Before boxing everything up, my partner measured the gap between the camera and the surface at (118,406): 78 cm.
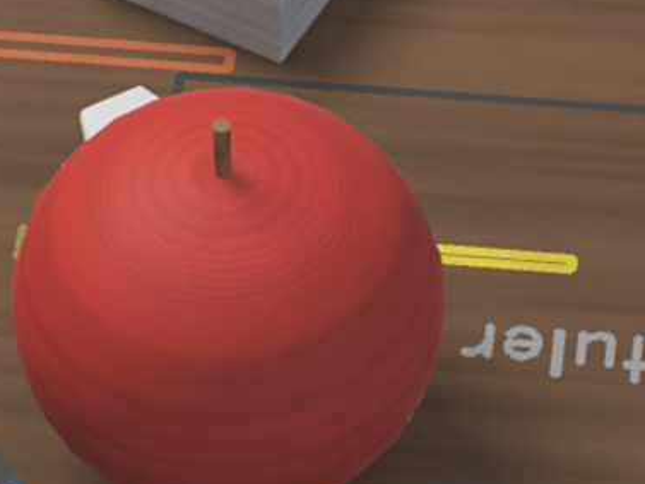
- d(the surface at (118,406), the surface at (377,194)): 5 cm
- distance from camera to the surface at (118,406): 78 cm
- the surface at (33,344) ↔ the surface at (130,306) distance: 2 cm
